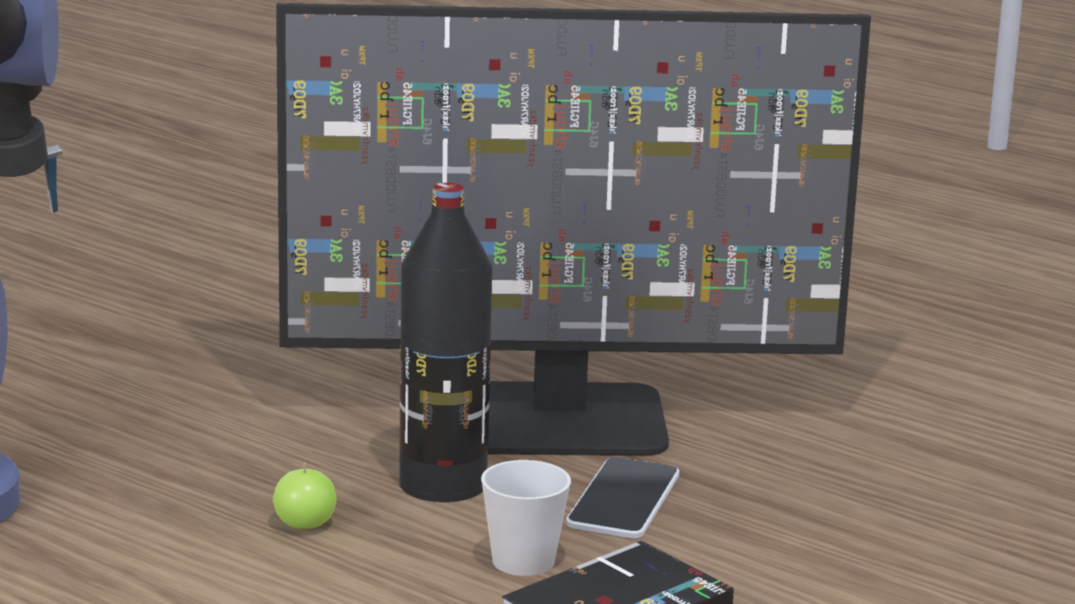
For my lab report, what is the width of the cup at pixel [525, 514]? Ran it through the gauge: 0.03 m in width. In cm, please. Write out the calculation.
Physical size ~ 3.0 cm (as stated)
So the width is 3.0 cm.
